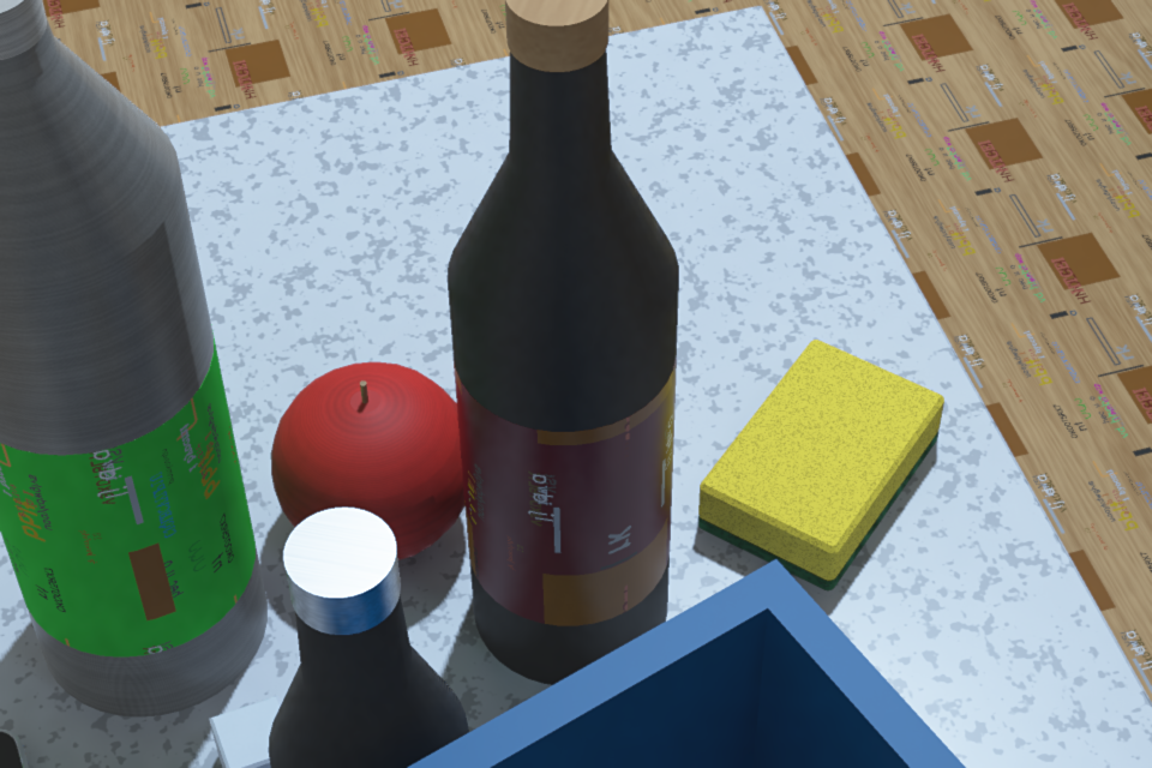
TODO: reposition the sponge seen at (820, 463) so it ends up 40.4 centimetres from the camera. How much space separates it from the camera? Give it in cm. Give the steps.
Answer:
Actual size ≈ 6.6 cm
Edge pixels: (754, 415), (888, 509)
Size in pixels = √((888 - 754)² + (509 - 415)²) = 164 px
Focal length ≈ 2180 px
Depth = focal length × actual size / size in pixels = 2180 × 6.6 / 164 = 87.7 cm
